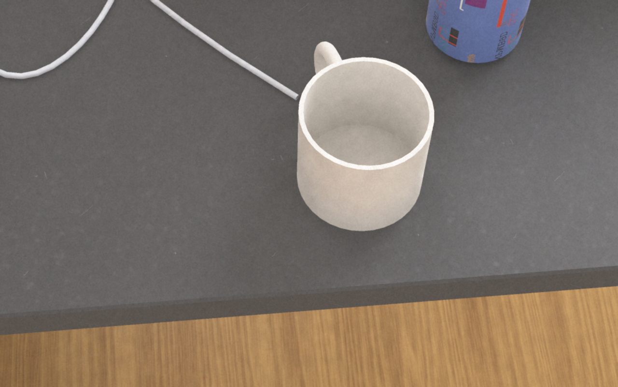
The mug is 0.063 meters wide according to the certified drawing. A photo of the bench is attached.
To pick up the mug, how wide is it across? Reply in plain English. The true width of the mug is 0.063 meters.
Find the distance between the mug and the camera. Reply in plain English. In camera coordinates, the mug has a depth of 0.632 meters.
